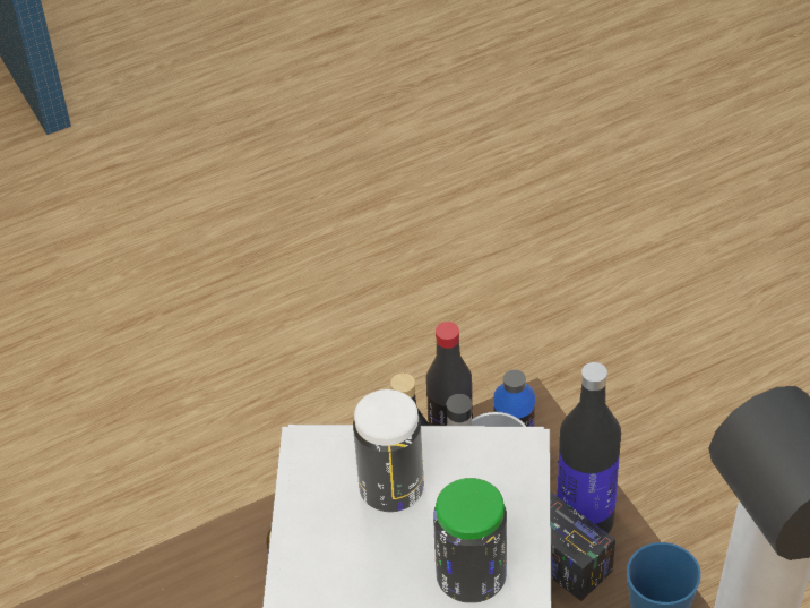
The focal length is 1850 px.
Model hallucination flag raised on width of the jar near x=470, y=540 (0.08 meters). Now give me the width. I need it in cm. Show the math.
Depth ≈ 189.8 cm
Edge pixels: (434, 540), (506, 540)
Span in pixels = 506 − 434 = 72 px
True span = depth × span in pixels ÷ focal length = 189.8 × 72 ÷ 1850 = 7.4 cm
